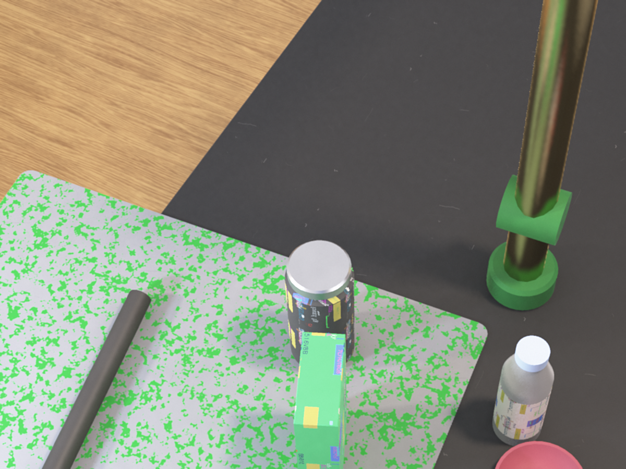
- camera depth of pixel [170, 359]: 132.2 cm
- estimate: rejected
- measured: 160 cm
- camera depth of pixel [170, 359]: 160 cm
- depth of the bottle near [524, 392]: 141.9 cm
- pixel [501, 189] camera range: 174.1 cm
